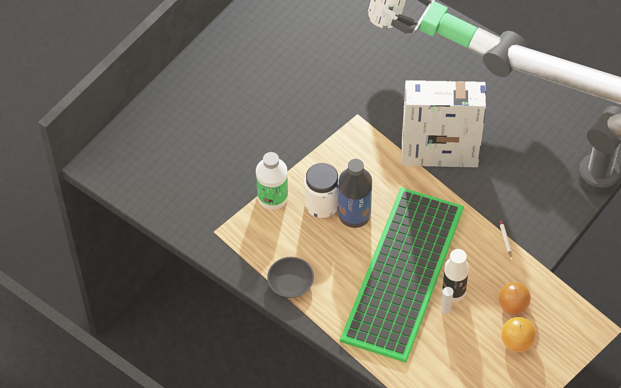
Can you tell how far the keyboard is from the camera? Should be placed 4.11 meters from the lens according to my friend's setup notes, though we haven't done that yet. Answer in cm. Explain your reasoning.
Real span ≈ 13.0 cm
Opposite edges: (370, 262), (434, 286)
Apparent span = √((434 − 370)² + (286 − 262)²) = 68 px
Focal length ≈ 1700 px
Depth = focal length × real span / apparent span = 1700 × 13.0 / 68 = 325.0 cm
